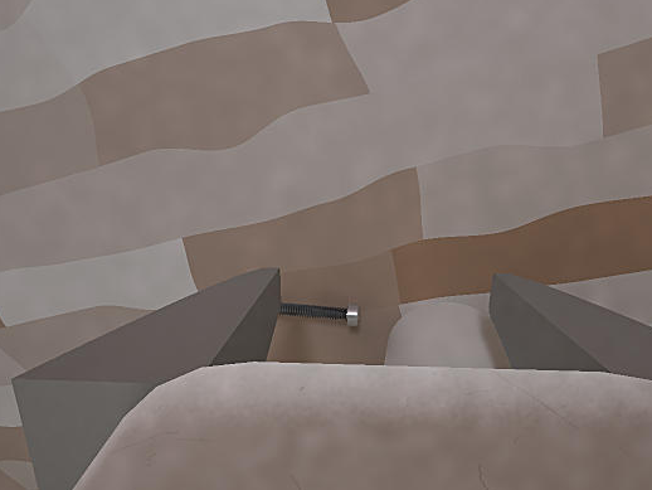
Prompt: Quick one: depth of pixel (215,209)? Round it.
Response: 19 centimetres

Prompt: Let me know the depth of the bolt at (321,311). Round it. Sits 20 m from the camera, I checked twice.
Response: That 20 m doesn't fit this picture. I'd estimate 20 centimetres.

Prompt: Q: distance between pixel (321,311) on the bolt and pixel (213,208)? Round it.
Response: 6 centimetres

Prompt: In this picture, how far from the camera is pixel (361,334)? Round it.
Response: 21 centimetres

